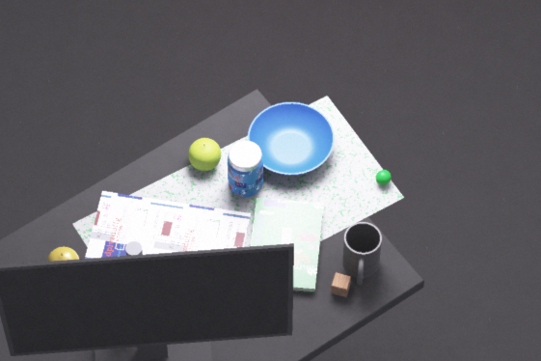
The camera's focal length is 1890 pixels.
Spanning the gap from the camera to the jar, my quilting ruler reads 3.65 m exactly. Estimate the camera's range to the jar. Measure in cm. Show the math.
Distance from the camera = 365.0 cm (as stated)
Answer: 365.0 cm
